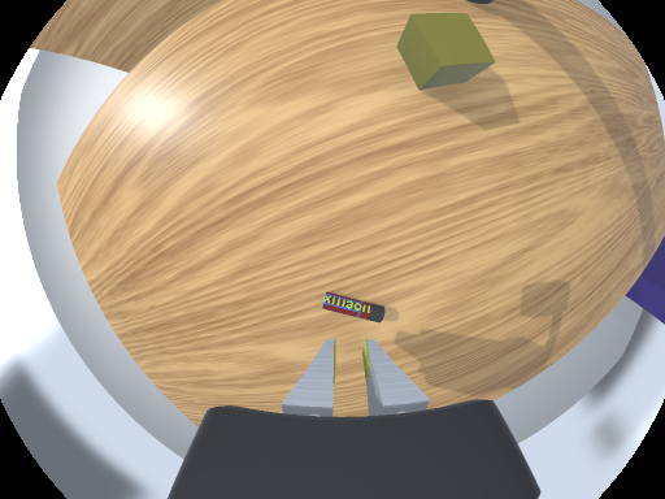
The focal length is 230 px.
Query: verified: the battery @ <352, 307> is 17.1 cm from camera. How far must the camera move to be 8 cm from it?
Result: 9.1 cm
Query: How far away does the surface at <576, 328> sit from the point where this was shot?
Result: 19.5 cm
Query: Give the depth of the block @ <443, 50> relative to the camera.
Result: 8.4 cm
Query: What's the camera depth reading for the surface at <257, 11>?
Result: 10.8 cm
